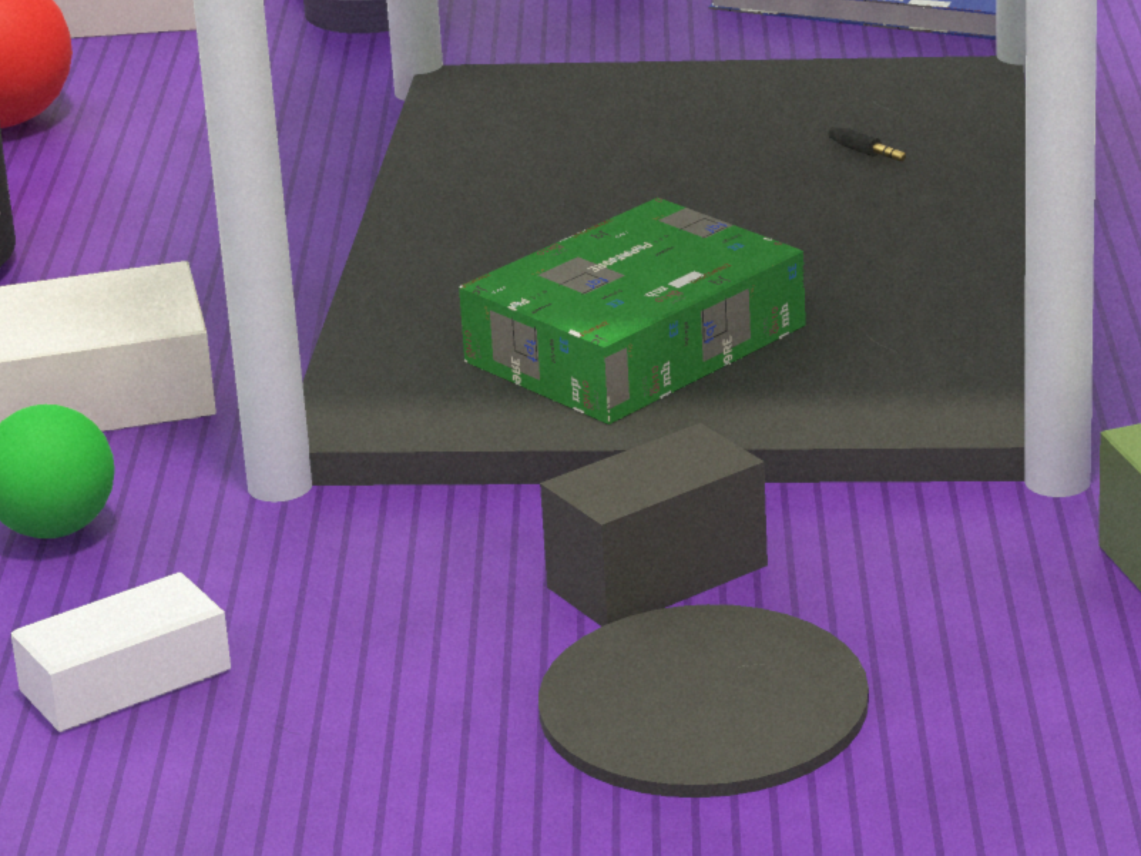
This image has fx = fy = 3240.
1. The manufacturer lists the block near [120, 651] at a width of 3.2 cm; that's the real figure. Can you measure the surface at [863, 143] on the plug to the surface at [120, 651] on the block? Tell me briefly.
Straight line: 41.4 cm.
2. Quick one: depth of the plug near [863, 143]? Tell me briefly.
122.2 cm.
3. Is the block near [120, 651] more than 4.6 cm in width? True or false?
false
